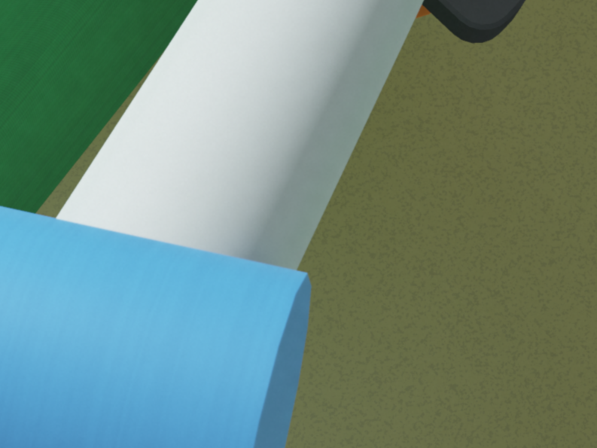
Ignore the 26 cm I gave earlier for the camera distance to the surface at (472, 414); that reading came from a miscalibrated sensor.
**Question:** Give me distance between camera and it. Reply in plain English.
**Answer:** That's 91 cm.

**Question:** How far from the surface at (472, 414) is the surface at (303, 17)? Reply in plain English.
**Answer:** approx 45 cm

